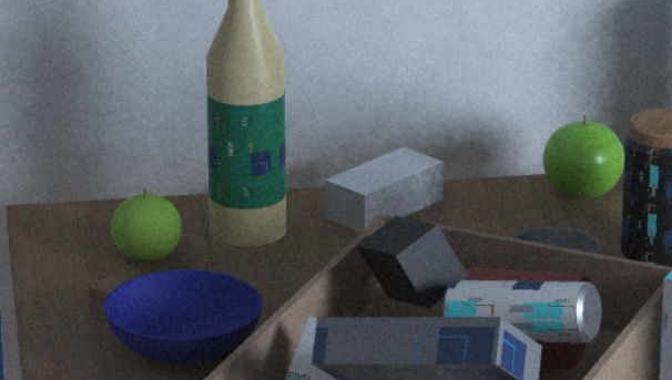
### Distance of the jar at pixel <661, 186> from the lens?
Around 296 cm.

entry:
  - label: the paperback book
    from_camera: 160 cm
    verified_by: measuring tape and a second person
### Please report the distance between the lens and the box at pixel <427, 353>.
Around 255 cm.

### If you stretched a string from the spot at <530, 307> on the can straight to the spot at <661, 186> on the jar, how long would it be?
Around 31 cm.

